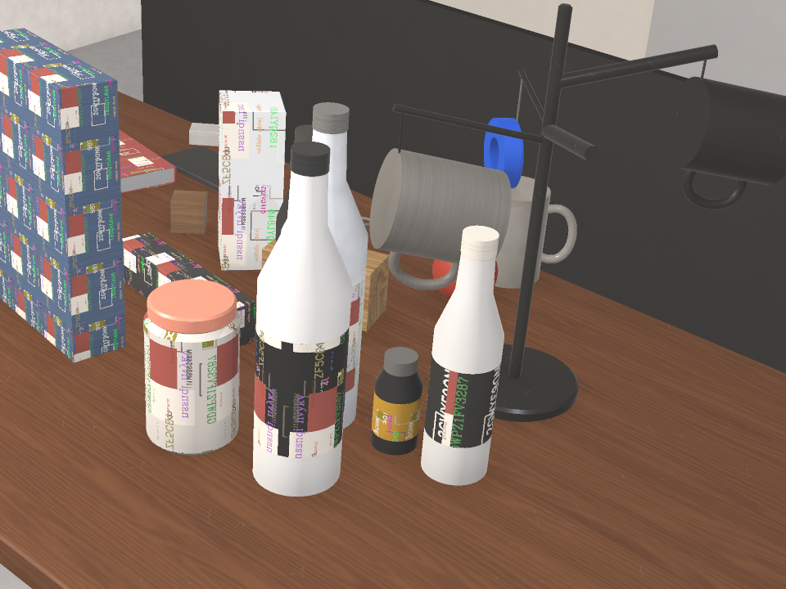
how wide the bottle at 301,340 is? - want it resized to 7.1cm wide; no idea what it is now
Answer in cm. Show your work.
Distance ≈ 98.1 cm
Edges: (257, 317), (349, 320)
Span in the image = √((349 - 257)² + (320 - 317)²) = 92 px
Focal length ≈ 1220 px
Actual span = distance × span in the image / focal length = 98.1 × 92 / 1220 = 7.4 cm
